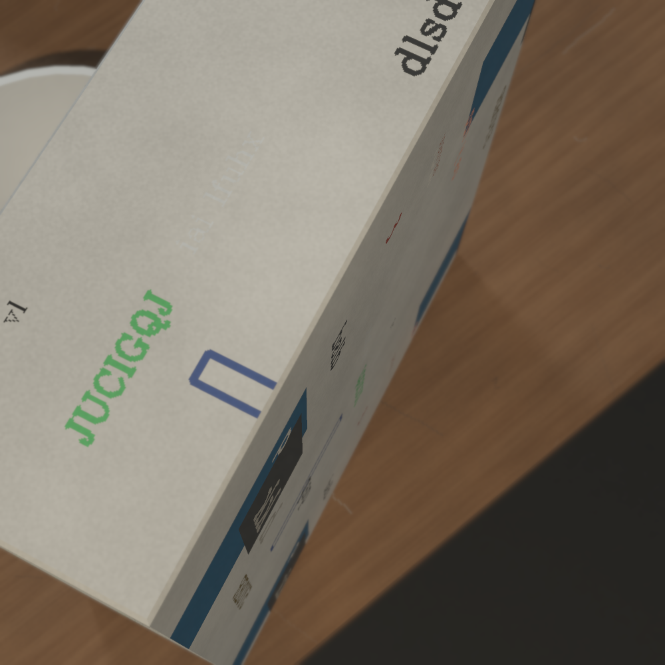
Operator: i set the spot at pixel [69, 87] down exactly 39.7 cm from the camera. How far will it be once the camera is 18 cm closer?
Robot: 21.7 cm.
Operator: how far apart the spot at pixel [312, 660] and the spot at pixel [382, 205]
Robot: Approx. 110.4 cm.
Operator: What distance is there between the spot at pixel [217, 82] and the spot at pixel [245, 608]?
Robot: Approx. 14.8 cm.
